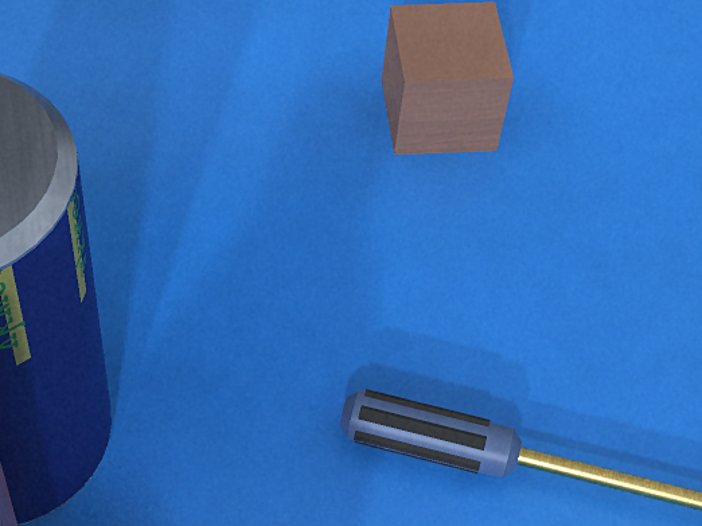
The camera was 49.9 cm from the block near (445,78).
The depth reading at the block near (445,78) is 49.9 cm.
